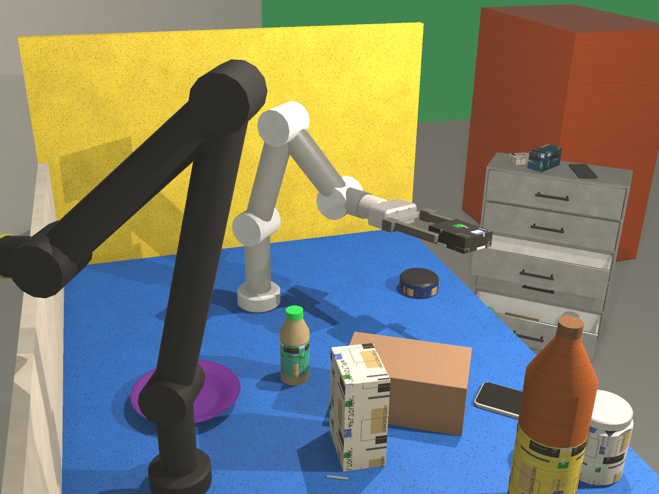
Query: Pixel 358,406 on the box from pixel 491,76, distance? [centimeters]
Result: 316.6 centimeters
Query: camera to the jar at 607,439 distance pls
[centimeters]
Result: 104.4 centimeters
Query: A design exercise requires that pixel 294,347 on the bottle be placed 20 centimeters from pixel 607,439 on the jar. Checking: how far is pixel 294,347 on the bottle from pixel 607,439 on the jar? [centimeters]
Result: 51.1 centimeters
